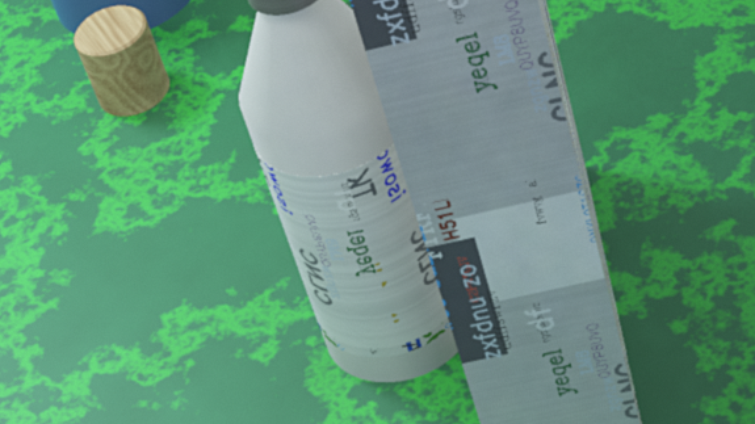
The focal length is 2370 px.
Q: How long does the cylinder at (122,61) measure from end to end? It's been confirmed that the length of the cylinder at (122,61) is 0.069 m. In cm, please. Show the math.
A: Actual size ≈ 6.9 cm, as given
So the length is 6.9 cm.
